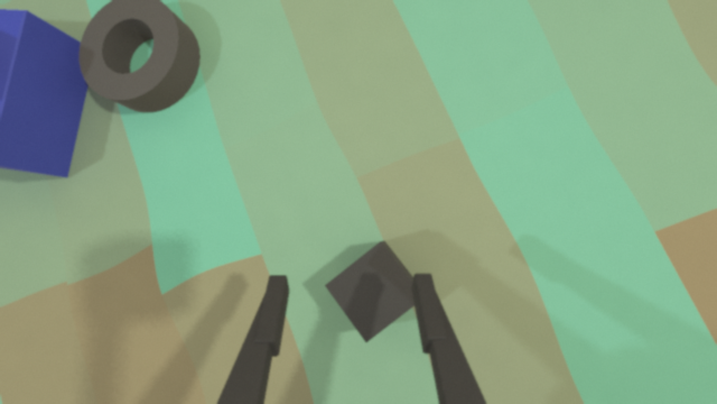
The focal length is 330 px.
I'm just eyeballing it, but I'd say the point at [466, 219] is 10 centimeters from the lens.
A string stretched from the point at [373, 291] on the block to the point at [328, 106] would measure 10 centimeters.
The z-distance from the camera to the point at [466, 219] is 17 centimeters.
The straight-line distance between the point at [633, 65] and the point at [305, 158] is 17 centimeters.
